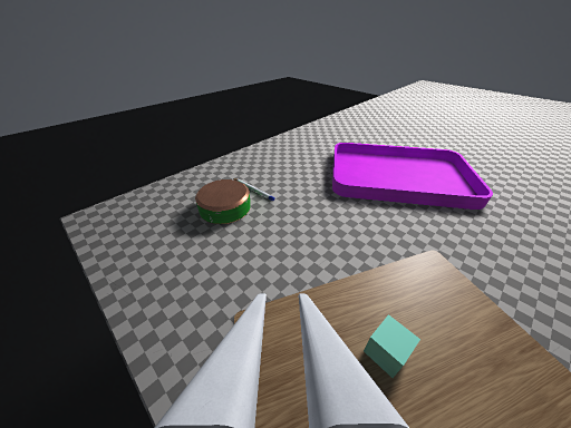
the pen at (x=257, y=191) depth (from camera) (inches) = 17.5
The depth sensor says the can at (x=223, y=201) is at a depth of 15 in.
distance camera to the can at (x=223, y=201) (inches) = 15
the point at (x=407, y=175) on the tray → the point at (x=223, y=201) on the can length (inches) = 14.8
